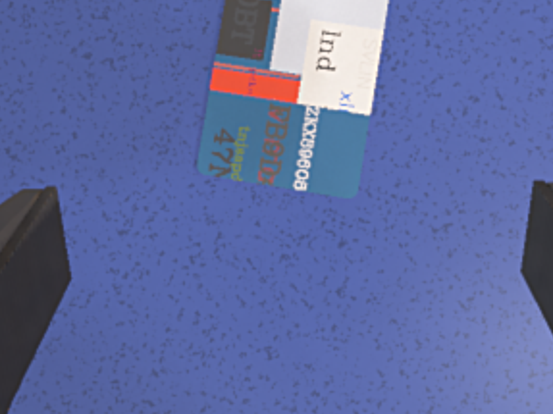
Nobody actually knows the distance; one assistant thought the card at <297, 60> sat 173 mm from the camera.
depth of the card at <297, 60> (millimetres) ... 226
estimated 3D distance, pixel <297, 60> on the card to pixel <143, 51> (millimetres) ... 52
